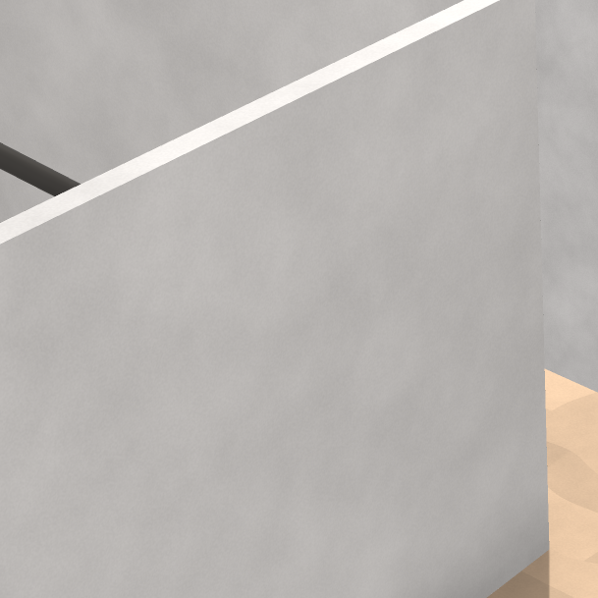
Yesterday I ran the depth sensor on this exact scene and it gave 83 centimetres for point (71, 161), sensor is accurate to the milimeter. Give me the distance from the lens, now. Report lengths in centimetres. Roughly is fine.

83 centimetres

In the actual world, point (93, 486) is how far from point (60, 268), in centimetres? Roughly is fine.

7 centimetres

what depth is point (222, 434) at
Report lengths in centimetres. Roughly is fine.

58 centimetres

